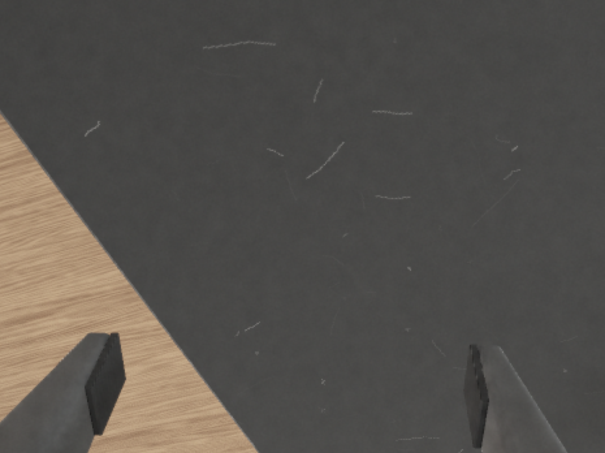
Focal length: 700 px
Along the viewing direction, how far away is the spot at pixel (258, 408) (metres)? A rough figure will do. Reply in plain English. It's roughly 0.23 m from the lens.
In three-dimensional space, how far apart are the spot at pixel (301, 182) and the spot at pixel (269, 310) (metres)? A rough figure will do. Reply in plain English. Around 0.05 m, point to point.
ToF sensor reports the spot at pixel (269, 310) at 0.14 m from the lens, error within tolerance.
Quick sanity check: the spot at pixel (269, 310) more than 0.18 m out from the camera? No.
